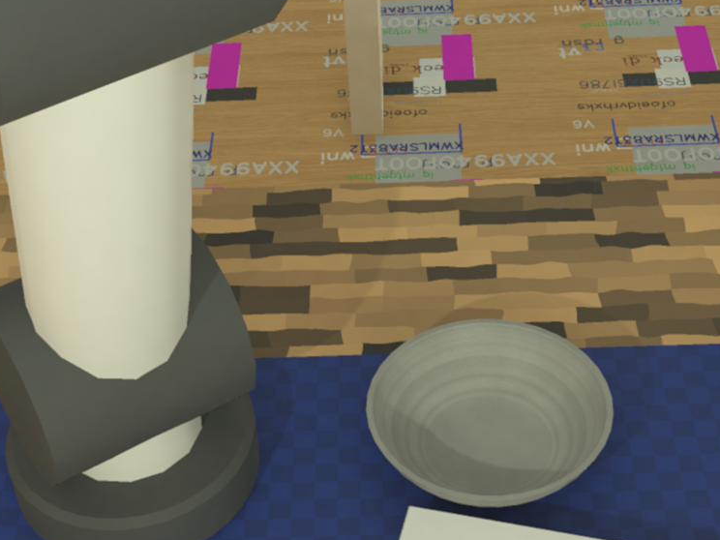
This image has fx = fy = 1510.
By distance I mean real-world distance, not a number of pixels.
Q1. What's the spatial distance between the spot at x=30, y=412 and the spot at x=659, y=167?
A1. 59.8 inches.

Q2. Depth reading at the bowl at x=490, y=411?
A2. 31.8 inches.

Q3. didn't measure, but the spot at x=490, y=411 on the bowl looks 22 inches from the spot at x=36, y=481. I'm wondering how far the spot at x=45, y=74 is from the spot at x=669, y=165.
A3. 66.7 inches.

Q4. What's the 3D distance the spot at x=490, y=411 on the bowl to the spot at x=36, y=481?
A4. 9.5 inches.

